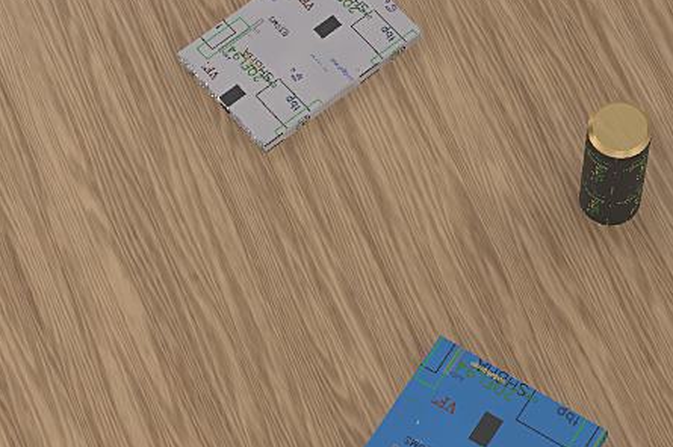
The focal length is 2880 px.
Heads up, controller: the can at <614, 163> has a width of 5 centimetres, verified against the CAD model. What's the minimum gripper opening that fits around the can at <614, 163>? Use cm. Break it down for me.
True span = 5.0 cm (from the question)
There's nothing to calculate: the width is 5.0 cm.
